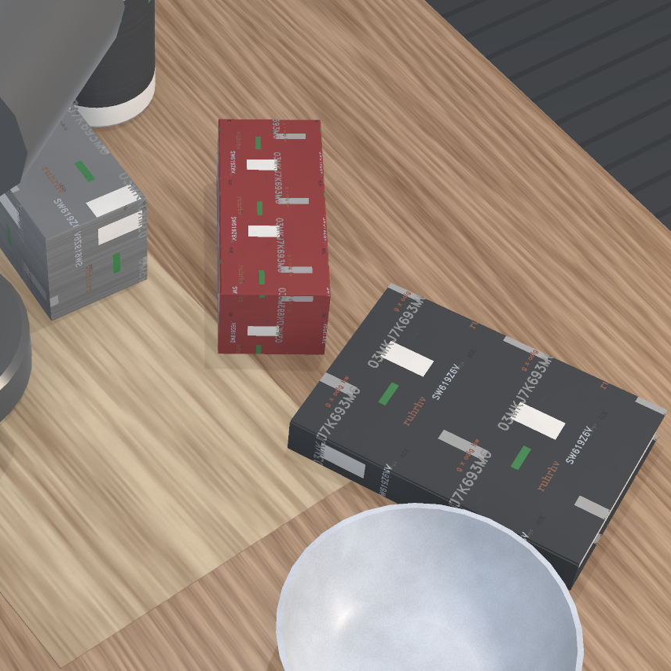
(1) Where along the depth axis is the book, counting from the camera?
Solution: Depth: 101.6 cm.
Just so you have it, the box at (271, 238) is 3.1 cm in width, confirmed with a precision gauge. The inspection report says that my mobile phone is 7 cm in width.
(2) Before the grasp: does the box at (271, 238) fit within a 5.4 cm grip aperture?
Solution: Yes.
